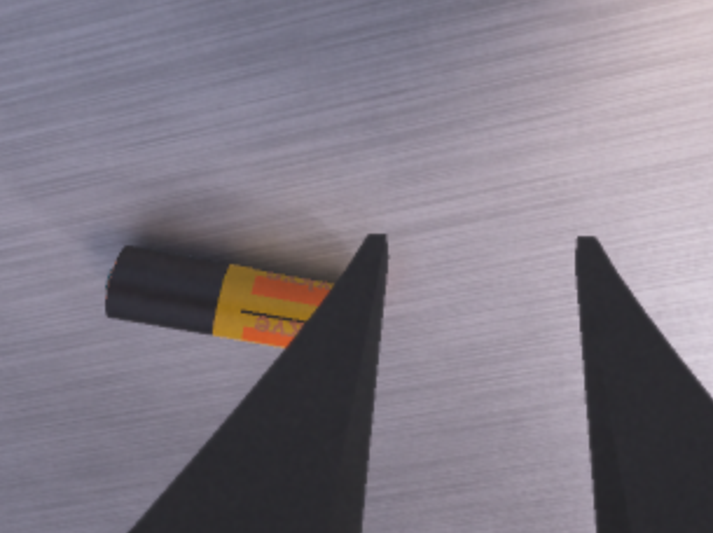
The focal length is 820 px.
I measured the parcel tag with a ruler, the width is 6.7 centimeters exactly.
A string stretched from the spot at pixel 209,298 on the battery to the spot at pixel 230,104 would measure 3.9 centimeters.
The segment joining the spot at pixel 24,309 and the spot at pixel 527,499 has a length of 13.3 centimeters.
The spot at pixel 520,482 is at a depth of 22.1 centimeters.
